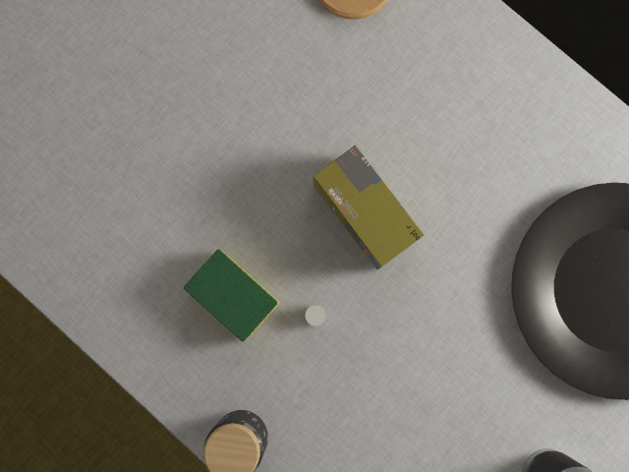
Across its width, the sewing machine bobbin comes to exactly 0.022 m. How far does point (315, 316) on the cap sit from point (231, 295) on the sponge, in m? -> 0.1 m
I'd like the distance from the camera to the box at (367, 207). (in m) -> 0.84 m
